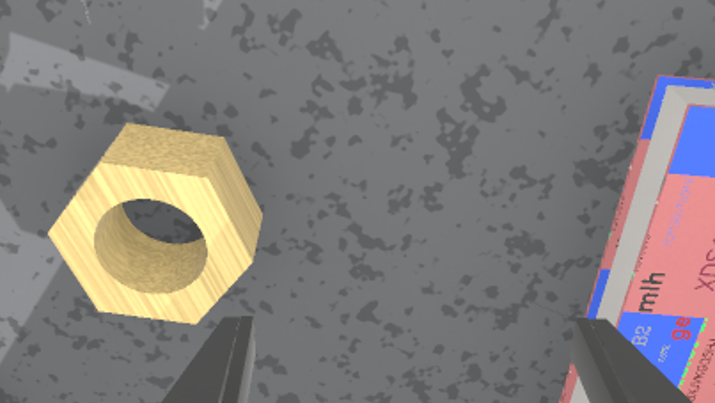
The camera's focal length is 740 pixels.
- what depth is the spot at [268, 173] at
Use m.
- 0.145 m
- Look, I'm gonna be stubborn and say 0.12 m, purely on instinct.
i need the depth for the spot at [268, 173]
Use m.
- 0.145 m
